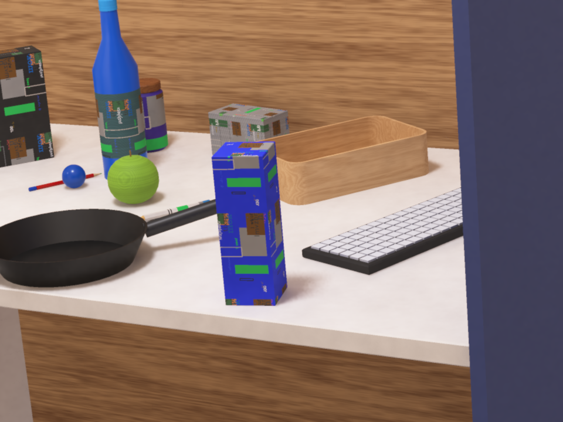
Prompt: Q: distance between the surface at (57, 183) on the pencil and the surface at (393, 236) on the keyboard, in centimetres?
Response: 70 centimeters

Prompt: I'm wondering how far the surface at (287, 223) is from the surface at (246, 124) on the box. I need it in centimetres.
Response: 37 centimeters

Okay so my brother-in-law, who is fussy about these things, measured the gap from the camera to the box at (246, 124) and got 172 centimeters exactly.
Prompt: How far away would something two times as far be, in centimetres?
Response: 344 centimeters

